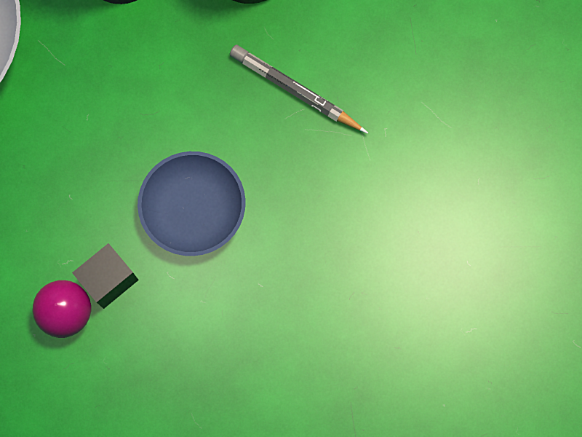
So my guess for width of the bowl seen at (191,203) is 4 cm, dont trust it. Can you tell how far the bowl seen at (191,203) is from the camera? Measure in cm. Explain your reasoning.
Physical size ≈ 8.1 cm
Edges: (137, 203), (244, 203)
Size in the image = 244 - 137 = 107 px
Focal length ≈ 1080 px
Depth = focal length * physical size / size in the image = 1080 * 8.1 / 107 = 81.8 cm
